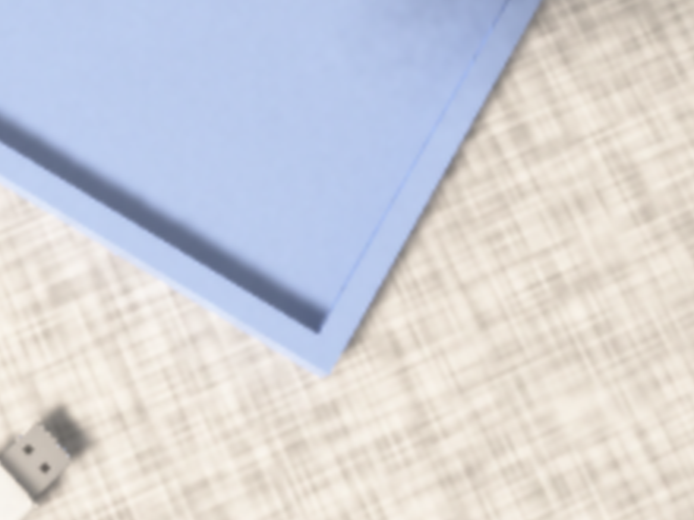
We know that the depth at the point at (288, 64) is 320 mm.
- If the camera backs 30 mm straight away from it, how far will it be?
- 350 mm
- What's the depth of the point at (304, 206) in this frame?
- 316 mm
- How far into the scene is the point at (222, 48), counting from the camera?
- 318 mm
